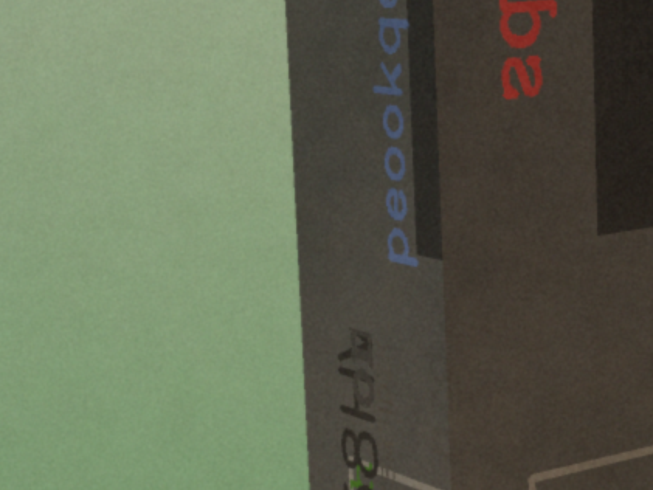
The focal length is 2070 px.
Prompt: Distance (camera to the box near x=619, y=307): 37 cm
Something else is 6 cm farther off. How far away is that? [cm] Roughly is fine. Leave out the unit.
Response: 43

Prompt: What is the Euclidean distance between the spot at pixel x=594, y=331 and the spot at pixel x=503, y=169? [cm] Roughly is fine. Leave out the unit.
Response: 4

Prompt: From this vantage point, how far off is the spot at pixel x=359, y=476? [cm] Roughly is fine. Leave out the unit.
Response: 38

